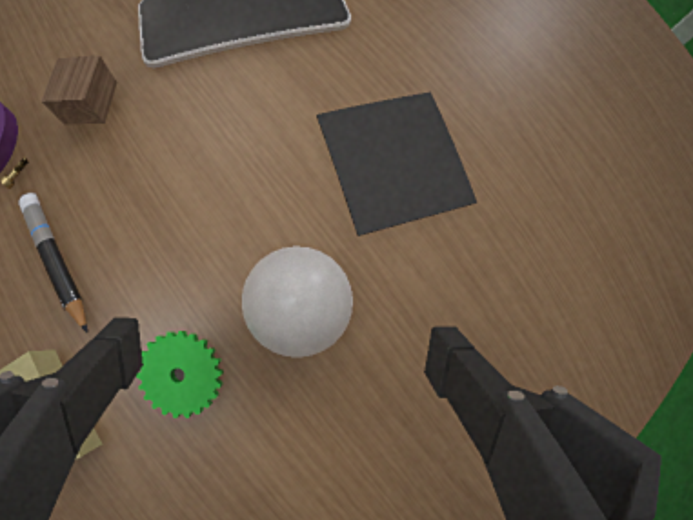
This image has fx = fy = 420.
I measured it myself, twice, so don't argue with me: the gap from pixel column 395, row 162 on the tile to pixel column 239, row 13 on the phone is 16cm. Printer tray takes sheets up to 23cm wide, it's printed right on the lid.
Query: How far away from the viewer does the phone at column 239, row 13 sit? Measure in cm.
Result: 26
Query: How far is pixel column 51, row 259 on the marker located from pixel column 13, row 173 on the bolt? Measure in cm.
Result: 8
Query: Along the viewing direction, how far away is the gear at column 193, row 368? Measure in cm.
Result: 22
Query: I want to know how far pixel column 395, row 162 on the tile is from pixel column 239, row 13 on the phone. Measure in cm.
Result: 16
